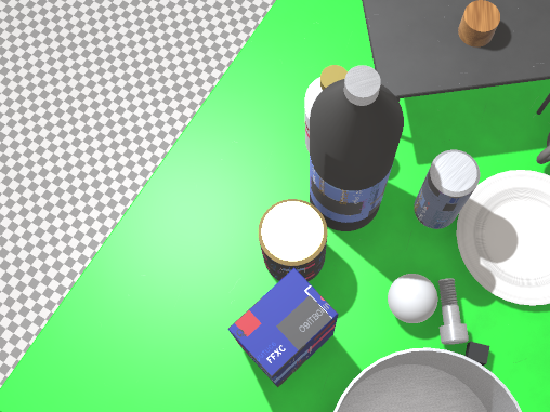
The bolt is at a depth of 845 millimeters.
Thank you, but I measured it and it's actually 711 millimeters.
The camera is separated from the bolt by 711 millimeters.
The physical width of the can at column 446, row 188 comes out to 42 millimeters.
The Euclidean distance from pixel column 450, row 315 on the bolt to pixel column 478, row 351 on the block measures 43 millimeters.
